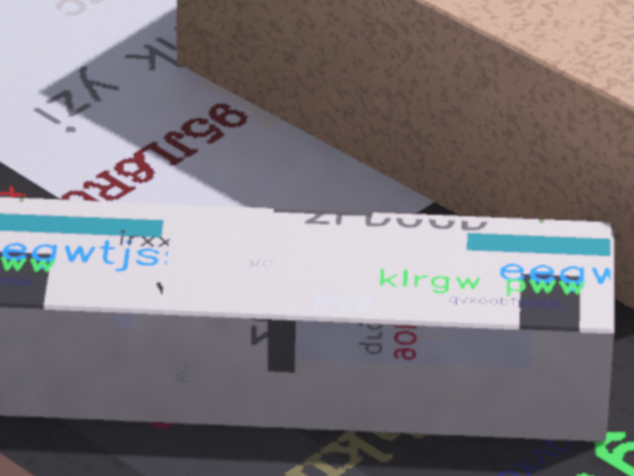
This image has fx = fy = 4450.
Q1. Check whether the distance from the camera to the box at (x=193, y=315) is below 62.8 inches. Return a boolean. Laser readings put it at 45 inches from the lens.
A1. True

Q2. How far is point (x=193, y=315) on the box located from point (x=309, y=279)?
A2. ~1.3 inches.

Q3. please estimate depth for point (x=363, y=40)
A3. ~48.5 inches.

